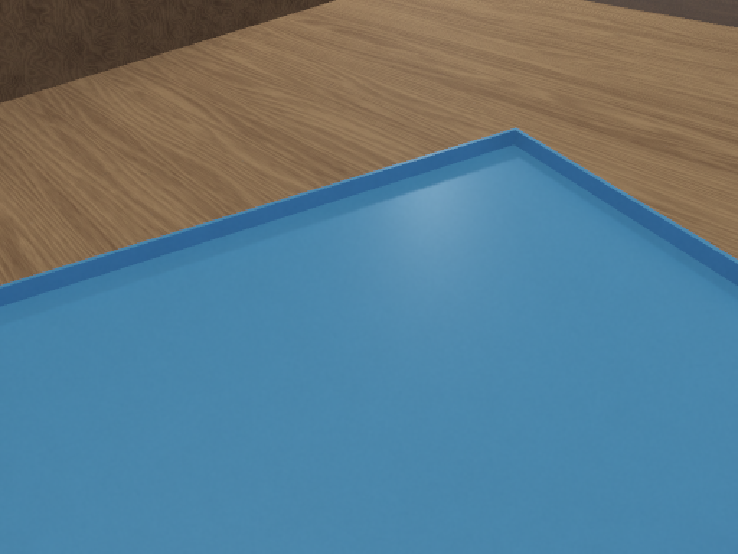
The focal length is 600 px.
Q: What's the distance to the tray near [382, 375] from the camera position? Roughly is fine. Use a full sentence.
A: The camera sees the tray near [382, 375] at a depth of 21 centimetres.
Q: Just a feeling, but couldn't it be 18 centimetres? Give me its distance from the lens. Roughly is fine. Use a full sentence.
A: Along the camera's viewing axis, the tray near [382, 375] is 21 centimetres out.
